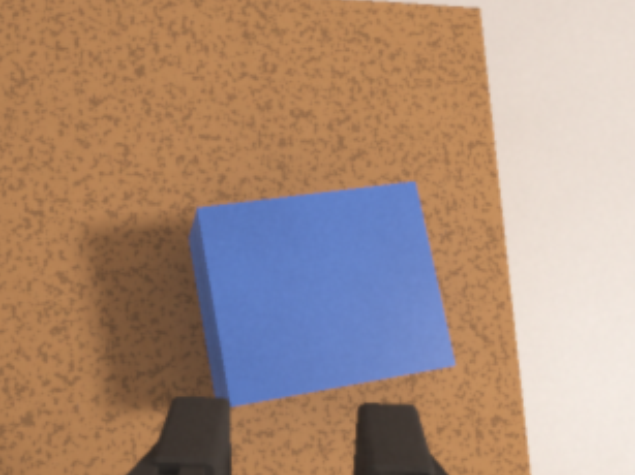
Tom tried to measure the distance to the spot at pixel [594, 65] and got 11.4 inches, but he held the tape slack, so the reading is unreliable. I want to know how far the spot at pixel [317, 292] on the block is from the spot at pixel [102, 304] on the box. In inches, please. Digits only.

1.9

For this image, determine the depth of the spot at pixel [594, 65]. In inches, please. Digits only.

9.6

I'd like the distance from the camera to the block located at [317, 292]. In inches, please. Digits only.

5.4

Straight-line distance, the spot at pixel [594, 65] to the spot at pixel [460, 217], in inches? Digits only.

4

